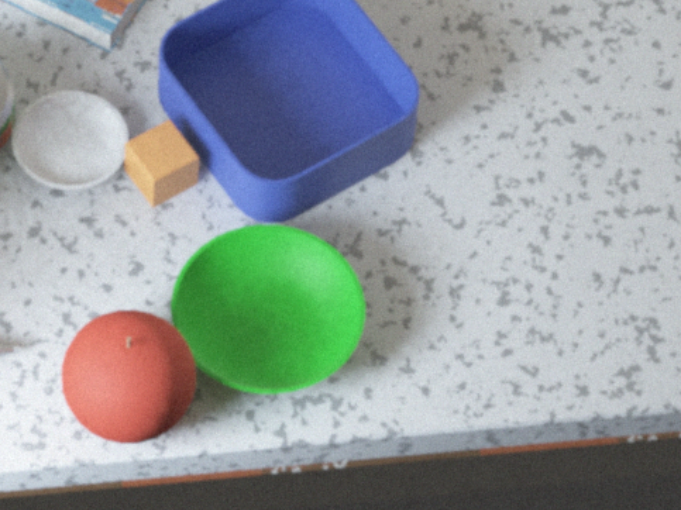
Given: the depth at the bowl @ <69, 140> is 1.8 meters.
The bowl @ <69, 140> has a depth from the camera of 1.8 meters.
